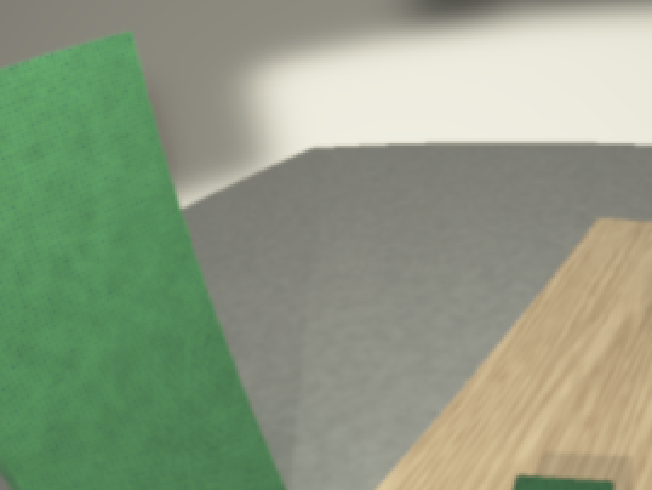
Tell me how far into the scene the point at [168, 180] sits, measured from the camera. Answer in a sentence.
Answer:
The point at [168, 180] has a depth from the camera of 1248 mm.
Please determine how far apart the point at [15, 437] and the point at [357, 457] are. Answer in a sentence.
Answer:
A string stretched from the point at [15, 437] to the point at [357, 457] would measure 1028 mm.
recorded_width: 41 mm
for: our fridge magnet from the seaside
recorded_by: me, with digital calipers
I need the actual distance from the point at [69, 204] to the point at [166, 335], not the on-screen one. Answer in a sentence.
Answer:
The vector from the point at [69, 204] to the point at [166, 335] has a length of 369 mm.
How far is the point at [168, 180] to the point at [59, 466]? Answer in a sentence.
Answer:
The point at [168, 180] and the point at [59, 466] are 649 mm apart.
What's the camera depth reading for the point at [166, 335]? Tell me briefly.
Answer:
The depth at the point at [166, 335] is 1266 mm.
